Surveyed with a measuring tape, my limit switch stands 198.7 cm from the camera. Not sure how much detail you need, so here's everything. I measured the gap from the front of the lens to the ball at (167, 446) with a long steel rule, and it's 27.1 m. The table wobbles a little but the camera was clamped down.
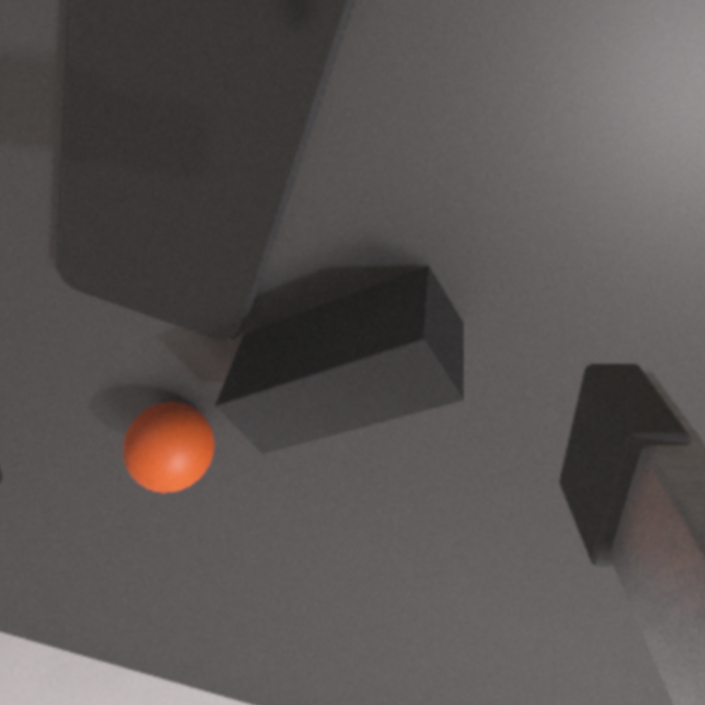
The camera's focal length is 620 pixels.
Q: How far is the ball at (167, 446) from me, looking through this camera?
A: That 27.1 m doesn't fit this picture. I'd estimate 27.1 cm.
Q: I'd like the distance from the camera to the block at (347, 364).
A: 20.8 cm
